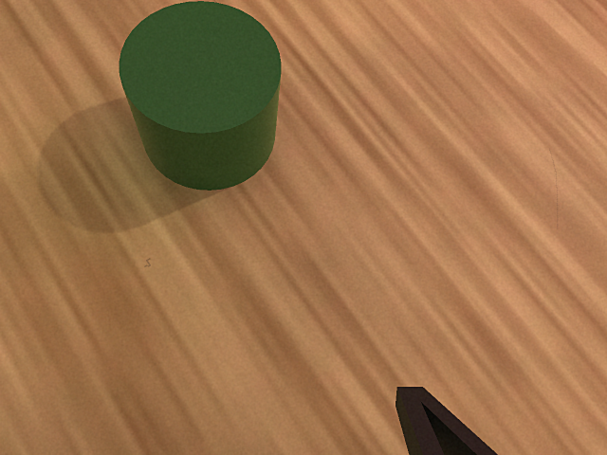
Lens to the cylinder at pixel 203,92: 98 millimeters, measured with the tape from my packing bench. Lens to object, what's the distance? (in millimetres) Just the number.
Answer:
98
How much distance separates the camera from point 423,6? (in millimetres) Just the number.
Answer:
142
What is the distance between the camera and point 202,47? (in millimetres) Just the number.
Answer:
102
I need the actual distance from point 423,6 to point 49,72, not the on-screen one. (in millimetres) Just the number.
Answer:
94
